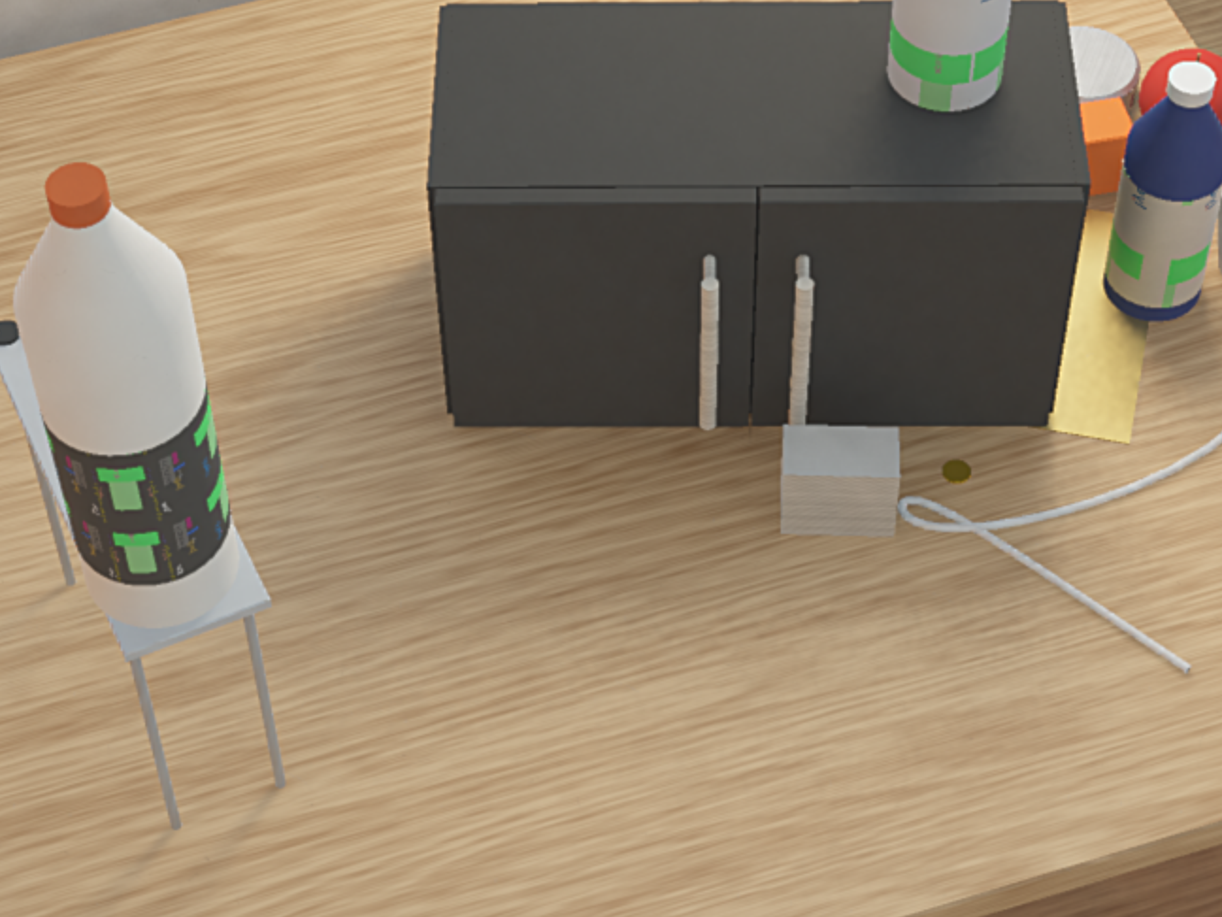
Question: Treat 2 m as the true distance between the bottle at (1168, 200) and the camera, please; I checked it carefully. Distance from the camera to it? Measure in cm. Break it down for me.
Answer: Distance from the camera = 200.0 cm (as stated)
So the depth is 200.0 cm.
